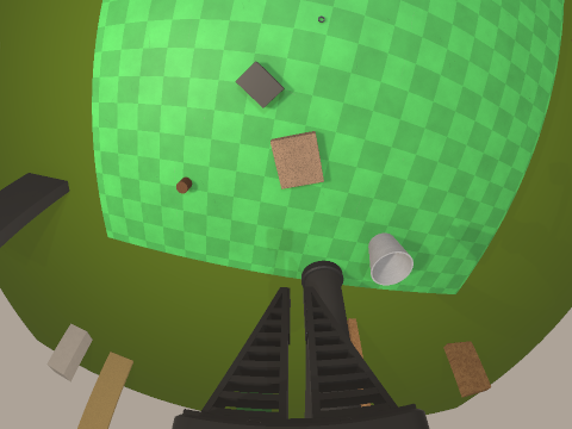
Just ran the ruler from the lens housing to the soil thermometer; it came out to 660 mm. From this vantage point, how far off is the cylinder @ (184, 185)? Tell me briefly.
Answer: Around 419 mm.
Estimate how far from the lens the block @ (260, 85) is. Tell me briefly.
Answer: Somewhere near 334 mm.
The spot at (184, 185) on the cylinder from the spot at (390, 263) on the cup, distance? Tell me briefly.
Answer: ~419 mm
